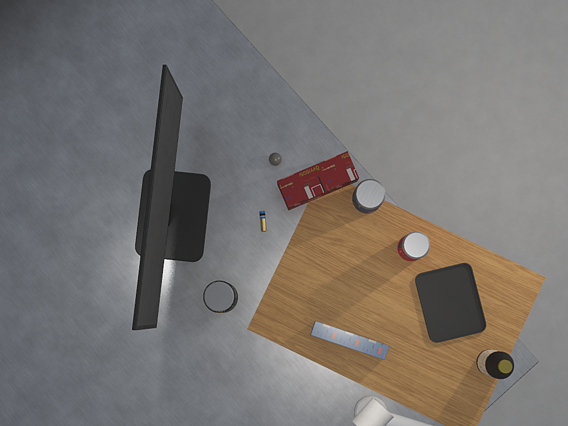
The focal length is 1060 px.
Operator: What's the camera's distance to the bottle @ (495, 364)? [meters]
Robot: Somewhere near 2.44 m.
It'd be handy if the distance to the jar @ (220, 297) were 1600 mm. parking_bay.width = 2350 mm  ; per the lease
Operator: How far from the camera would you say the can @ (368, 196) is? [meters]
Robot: Depth: 2.54 m.
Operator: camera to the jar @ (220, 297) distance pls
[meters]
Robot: I'd estimate 2.48 m.
